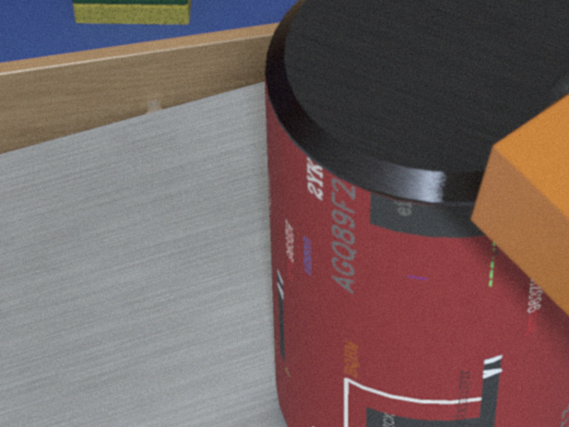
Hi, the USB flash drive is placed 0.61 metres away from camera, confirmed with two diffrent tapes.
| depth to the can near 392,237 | 0.386 metres |
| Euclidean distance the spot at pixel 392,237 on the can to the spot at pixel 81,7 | 1.184 metres |
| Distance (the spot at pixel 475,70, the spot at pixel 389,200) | 0.035 metres |
